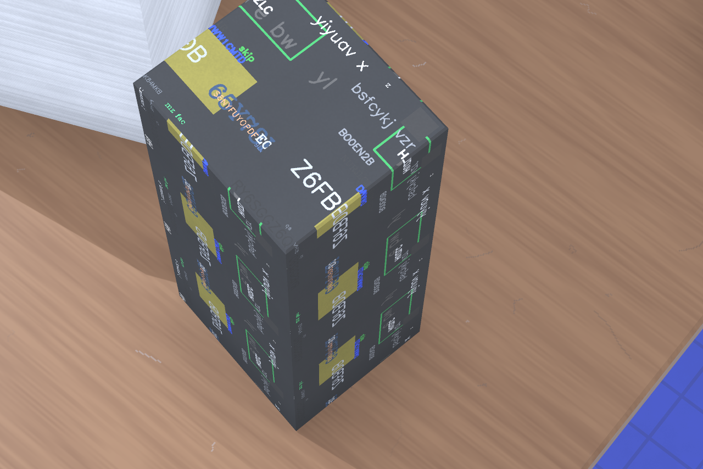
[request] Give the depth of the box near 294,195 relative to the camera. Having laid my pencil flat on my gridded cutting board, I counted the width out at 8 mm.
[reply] around 557 mm
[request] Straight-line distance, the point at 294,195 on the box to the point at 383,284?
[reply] around 105 mm
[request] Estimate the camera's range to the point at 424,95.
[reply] around 787 mm
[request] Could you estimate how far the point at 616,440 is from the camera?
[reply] around 1624 mm
